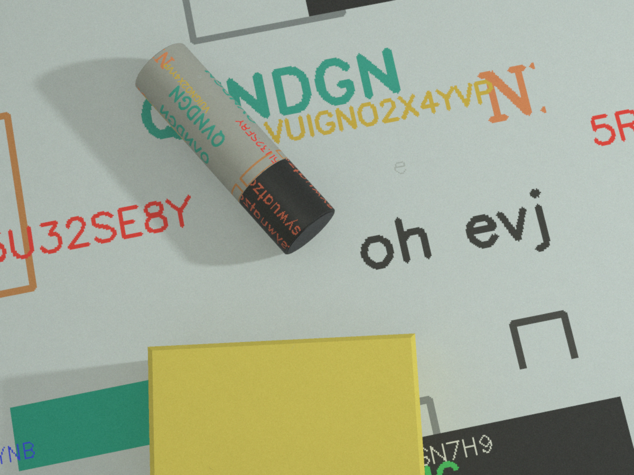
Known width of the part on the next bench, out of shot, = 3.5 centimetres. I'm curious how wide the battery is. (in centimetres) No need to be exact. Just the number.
2
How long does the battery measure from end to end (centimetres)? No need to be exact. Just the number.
7
